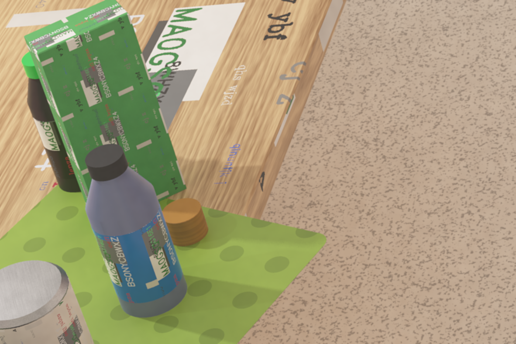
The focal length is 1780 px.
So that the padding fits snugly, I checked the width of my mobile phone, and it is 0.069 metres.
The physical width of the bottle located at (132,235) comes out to 0.05 metres.
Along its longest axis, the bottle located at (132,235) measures 0.14 metres.
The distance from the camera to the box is 1.45 metres.
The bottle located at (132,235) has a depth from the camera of 1.35 metres.
